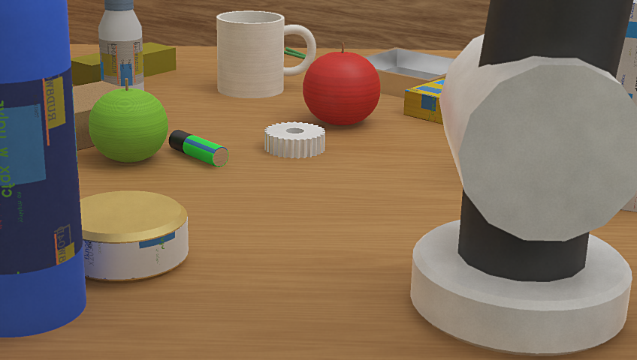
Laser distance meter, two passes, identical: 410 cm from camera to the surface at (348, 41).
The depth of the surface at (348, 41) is 410 cm.
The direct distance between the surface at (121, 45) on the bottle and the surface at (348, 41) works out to 313 cm.
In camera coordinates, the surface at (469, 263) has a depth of 58.4 cm.
